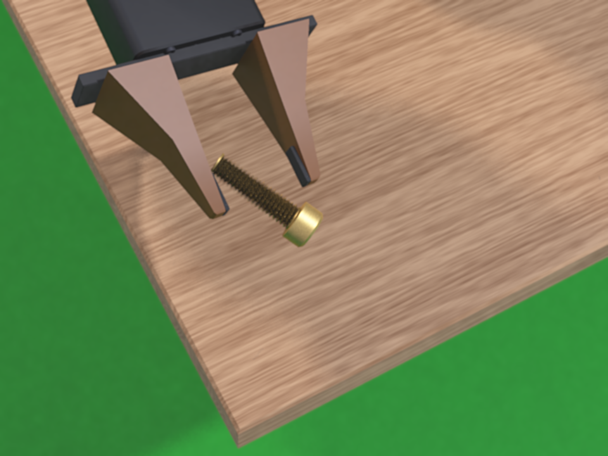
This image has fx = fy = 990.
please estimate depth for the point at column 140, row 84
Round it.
0.41 meters
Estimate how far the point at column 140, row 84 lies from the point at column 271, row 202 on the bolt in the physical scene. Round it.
0.08 meters
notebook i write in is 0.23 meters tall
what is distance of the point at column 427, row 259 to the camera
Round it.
0.57 meters
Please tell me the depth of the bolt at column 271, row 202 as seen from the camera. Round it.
0.43 meters
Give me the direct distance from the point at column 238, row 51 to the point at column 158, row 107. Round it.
0.06 meters
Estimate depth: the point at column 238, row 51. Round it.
0.45 meters
